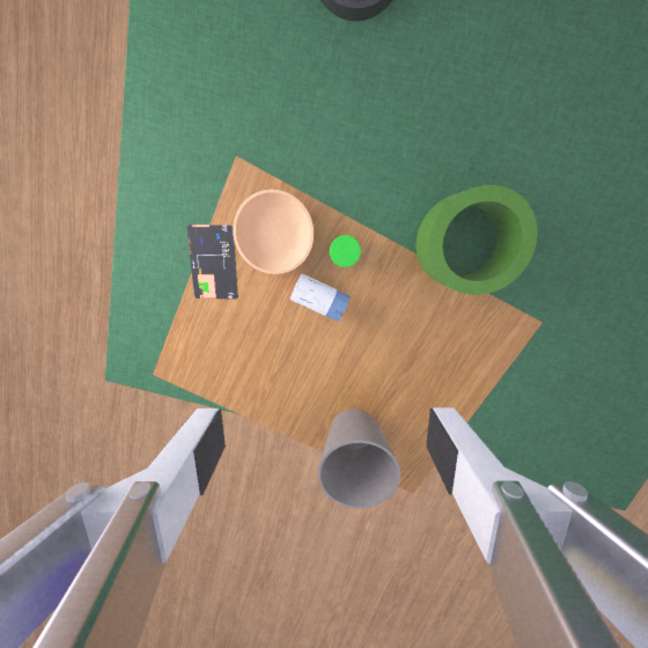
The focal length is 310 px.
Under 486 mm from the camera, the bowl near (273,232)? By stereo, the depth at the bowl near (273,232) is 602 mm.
No
